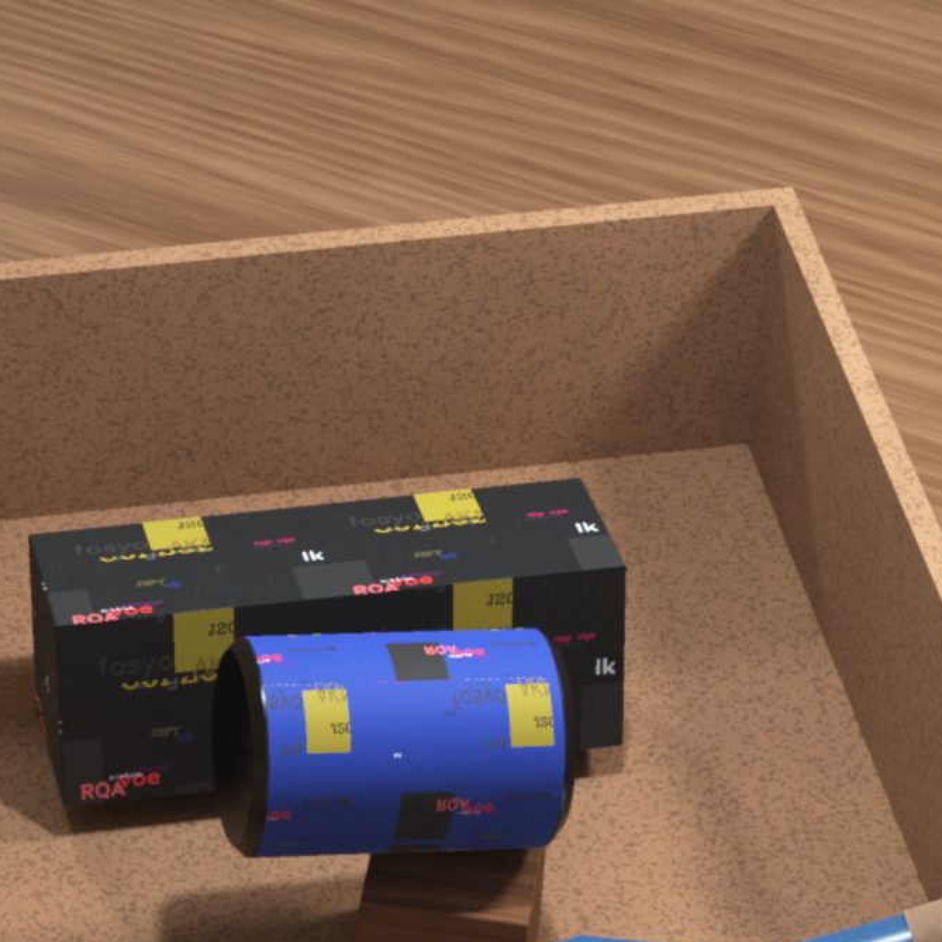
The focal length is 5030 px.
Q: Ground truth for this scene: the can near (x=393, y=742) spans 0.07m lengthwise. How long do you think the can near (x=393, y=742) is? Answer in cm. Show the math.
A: True size ≈ 7.0 cm (as stated)
So the length is 7.0 cm.
